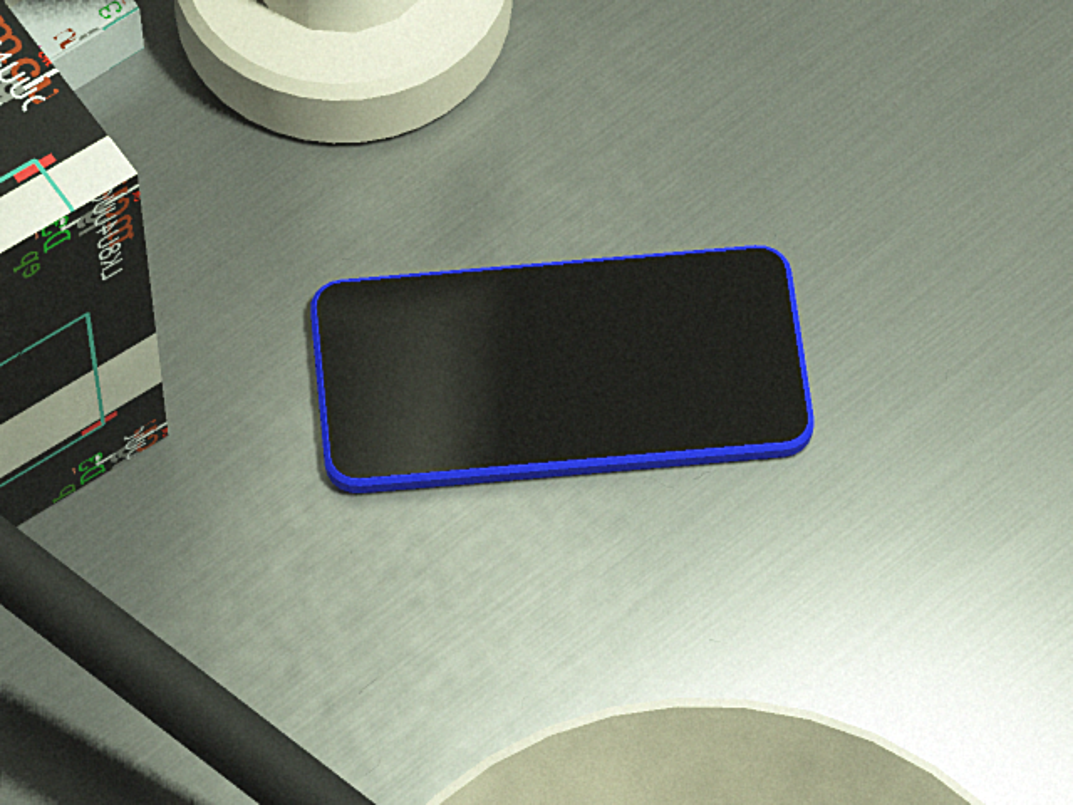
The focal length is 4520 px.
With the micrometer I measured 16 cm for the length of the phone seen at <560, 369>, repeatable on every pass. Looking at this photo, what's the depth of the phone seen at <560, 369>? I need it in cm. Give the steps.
True size ≈ 16.0 cm (from the question)
Edges: (318, 389), (801, 347)
Size in pixels = √((801 − 318)² + (389 − 347)²) = 485 px
Depth = focal length × true size ÷ size in pixels = 4520 × 16.0 ÷ 485 = 149.1 cm
